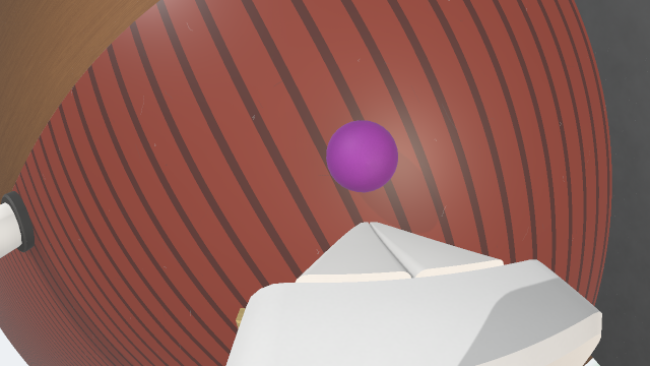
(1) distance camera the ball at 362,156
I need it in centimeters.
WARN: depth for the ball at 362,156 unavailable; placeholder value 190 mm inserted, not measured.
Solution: About 13.4 cm.
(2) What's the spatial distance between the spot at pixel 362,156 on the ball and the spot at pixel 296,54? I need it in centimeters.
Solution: About 8.5 cm.
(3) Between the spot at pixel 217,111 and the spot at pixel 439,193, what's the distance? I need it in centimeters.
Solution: About 17.2 cm.
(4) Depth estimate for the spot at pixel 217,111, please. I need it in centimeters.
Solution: About 16.8 cm.
